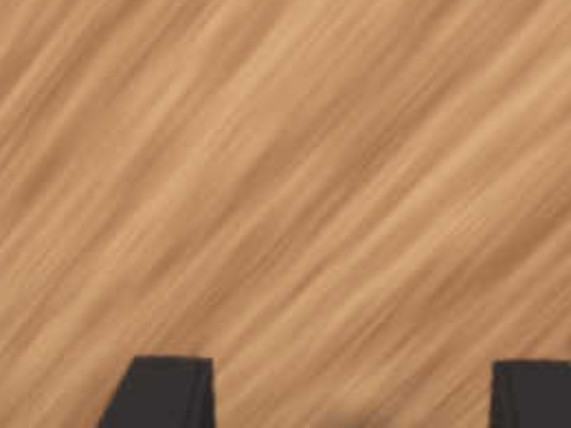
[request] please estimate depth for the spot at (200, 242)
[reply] 14.8cm
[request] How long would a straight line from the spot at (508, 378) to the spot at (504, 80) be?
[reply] 3.9cm
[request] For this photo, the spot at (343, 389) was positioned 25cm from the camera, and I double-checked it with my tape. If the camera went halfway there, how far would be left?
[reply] 12.5cm
